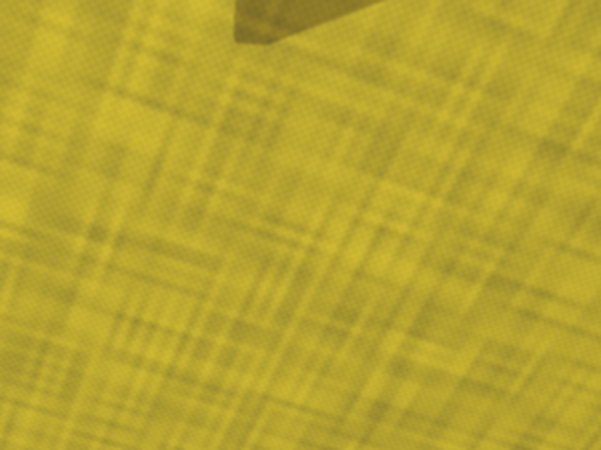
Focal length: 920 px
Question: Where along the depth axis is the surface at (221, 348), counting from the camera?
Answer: 241 millimeters

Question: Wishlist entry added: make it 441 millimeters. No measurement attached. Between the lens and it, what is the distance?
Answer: 241 millimeters

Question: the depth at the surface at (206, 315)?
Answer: 236 millimeters

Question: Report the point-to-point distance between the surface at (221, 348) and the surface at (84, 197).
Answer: 55 millimeters

